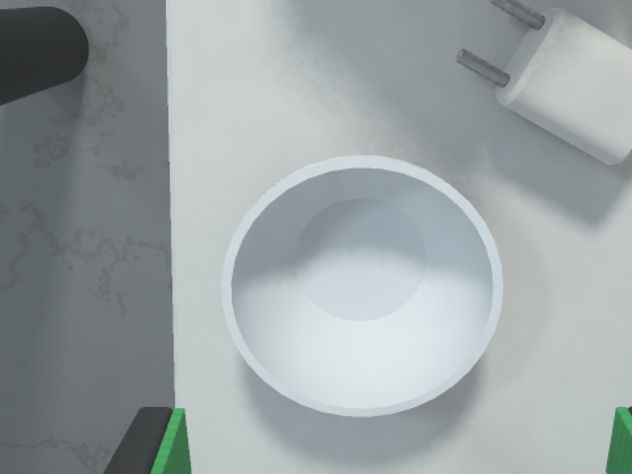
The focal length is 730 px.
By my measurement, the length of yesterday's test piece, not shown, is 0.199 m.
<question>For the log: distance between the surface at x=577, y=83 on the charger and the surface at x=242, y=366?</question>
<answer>0.149 m</answer>
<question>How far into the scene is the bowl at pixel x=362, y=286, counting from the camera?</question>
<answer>0.251 m</answer>
